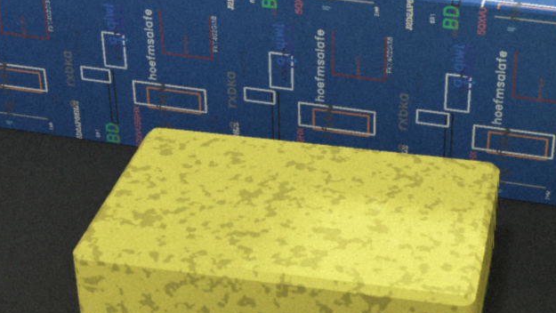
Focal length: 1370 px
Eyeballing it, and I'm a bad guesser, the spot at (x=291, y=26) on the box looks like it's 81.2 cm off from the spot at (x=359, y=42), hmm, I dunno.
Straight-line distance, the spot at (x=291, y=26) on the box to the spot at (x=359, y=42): 2.3 cm.
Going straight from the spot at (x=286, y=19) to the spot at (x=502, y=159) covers 8.5 cm.
